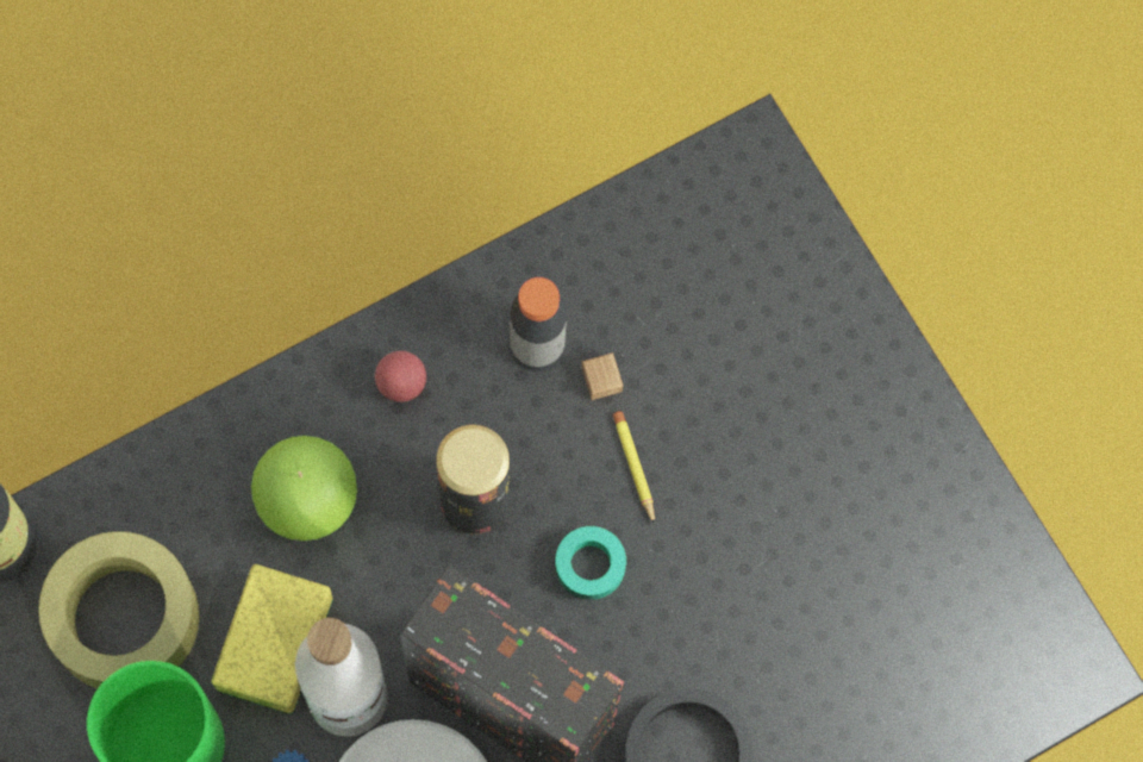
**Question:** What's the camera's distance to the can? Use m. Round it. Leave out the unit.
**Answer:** 2

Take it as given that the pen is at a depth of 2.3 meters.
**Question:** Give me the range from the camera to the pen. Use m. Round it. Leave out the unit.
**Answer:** 2.3

